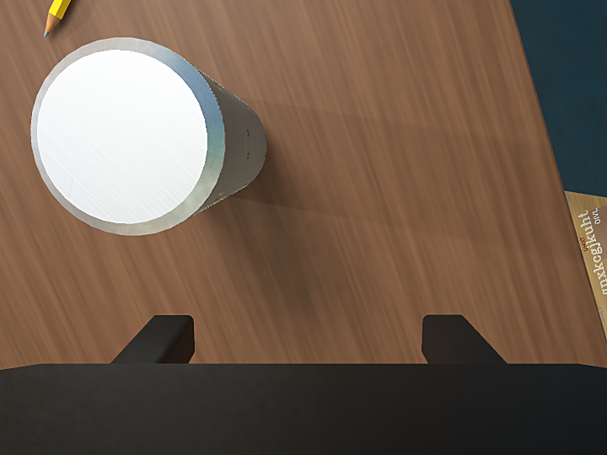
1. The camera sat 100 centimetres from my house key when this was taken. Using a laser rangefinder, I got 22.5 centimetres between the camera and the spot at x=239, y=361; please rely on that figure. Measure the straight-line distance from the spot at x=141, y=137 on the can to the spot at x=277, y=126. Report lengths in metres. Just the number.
0.111
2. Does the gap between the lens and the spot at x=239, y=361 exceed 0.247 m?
no
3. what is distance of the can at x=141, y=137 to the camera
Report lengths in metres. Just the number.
0.102
